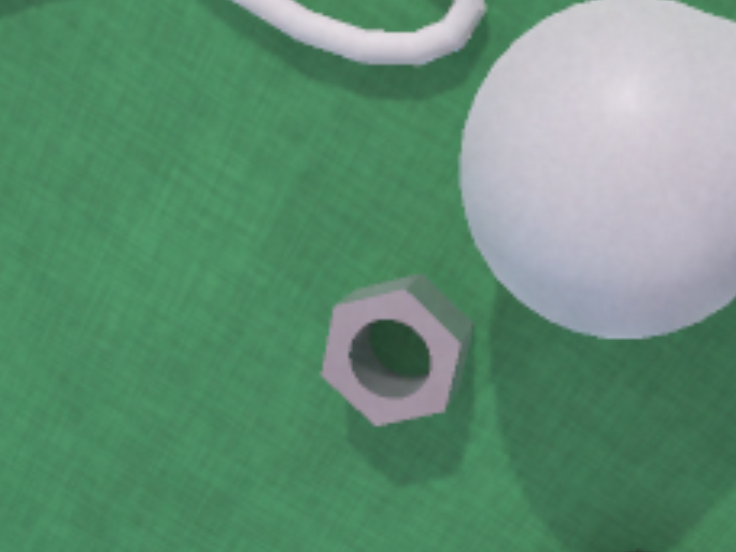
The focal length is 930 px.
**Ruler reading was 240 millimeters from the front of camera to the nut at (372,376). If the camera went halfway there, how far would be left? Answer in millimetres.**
120 millimeters

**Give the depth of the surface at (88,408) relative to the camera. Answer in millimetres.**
278 millimeters

